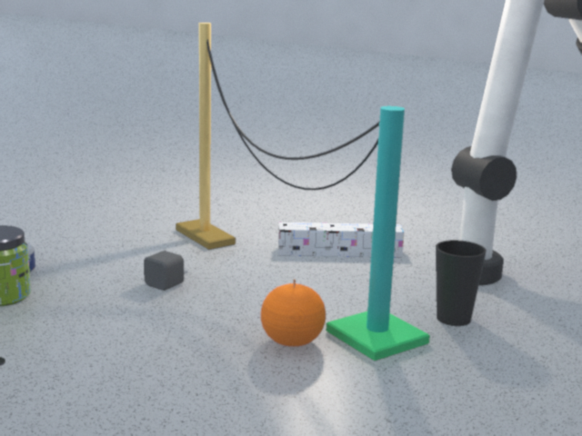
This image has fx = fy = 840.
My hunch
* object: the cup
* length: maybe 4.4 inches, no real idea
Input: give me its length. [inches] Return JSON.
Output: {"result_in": 4.5}
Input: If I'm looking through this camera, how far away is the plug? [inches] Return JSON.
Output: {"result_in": 46.9}
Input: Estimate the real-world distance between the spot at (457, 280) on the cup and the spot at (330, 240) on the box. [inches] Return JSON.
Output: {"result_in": 11.9}
